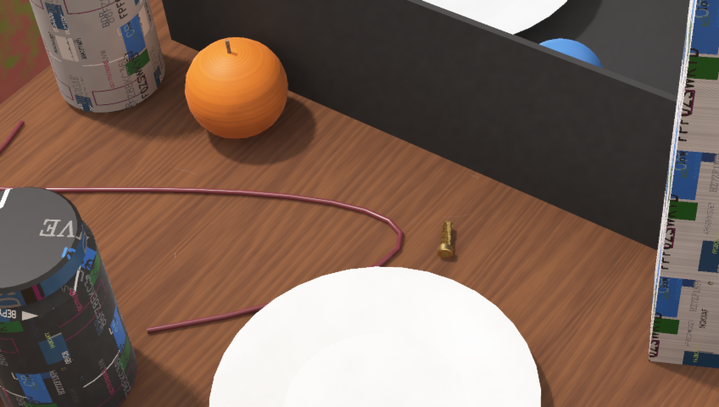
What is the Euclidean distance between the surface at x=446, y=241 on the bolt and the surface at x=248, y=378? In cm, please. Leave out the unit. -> 14.8
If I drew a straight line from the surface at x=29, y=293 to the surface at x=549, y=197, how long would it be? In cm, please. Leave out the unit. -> 32.6
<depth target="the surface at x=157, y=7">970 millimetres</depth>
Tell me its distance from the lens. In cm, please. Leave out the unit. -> 97
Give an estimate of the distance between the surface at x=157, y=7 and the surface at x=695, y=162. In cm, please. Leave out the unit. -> 48.6
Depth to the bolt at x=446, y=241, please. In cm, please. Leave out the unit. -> 78.8
